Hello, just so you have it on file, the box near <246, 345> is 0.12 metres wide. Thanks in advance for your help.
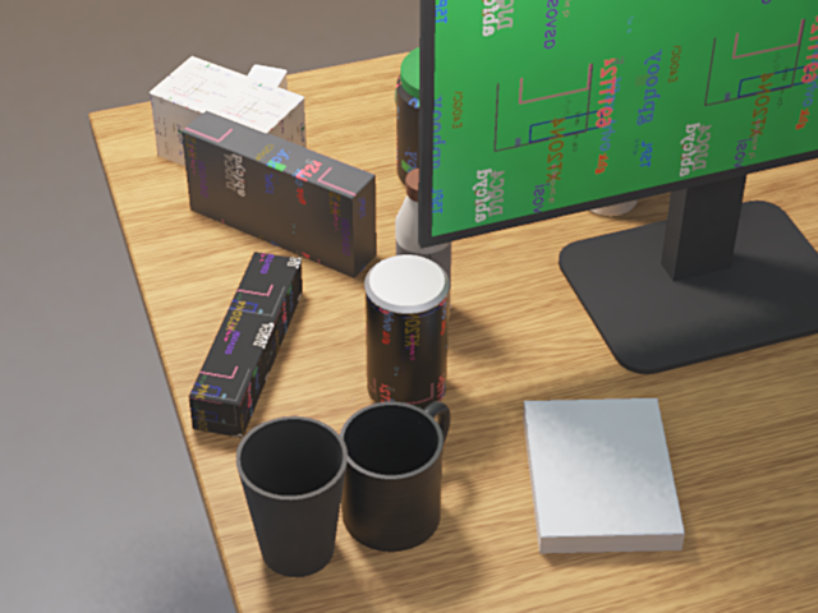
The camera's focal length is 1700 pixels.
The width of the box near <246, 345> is 0.12 metres.
